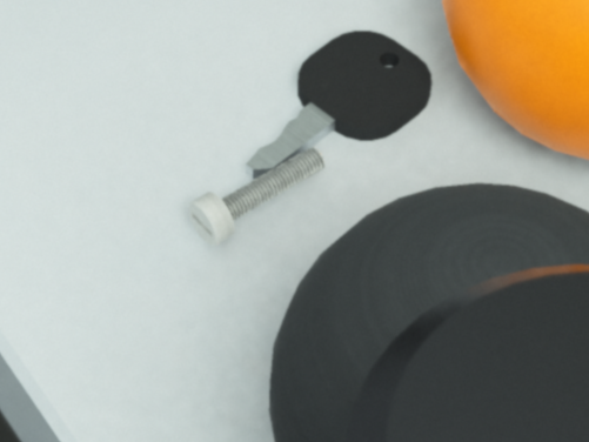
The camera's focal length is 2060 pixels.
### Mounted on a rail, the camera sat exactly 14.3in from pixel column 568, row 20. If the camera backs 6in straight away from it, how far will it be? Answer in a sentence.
That would be 20.3in.

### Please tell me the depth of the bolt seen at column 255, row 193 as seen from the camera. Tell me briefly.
15.3in from the camera.

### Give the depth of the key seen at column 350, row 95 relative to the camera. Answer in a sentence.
That's 16.1in.

